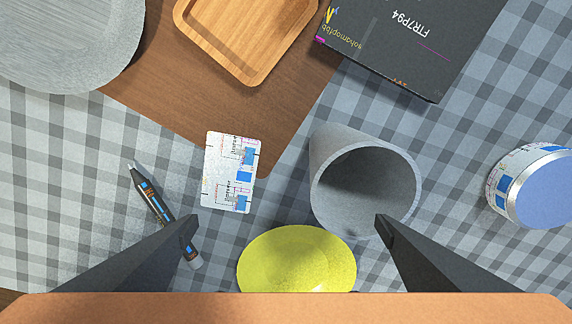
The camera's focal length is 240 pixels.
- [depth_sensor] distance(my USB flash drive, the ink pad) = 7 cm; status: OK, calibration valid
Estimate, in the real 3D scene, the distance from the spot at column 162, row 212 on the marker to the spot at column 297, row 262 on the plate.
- about 16.2 cm
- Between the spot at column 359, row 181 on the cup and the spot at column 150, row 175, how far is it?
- about 21 cm
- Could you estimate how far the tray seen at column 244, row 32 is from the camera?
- about 20.5 cm
